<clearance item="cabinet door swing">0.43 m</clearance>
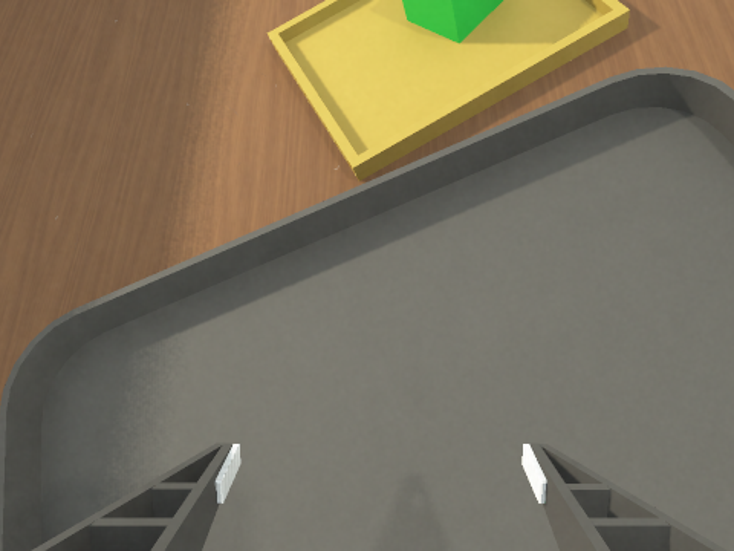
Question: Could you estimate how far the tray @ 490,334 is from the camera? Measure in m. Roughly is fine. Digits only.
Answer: 0.22

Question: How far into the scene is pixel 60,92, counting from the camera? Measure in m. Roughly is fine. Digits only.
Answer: 0.38

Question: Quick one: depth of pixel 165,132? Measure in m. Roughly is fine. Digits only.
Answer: 0.33

